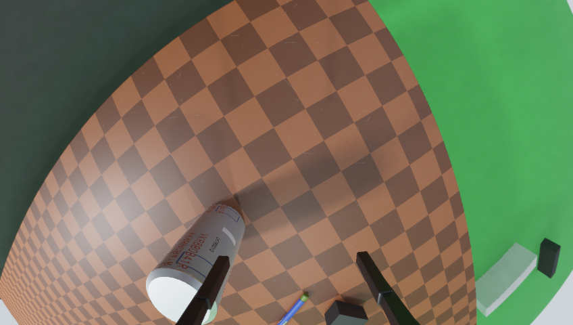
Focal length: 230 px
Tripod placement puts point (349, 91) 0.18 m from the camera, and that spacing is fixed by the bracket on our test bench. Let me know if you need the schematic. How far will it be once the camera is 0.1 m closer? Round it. That comes to 0.08 m.
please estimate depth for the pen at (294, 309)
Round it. The pen at (294, 309) has a depth from the camera of 0.21 m.
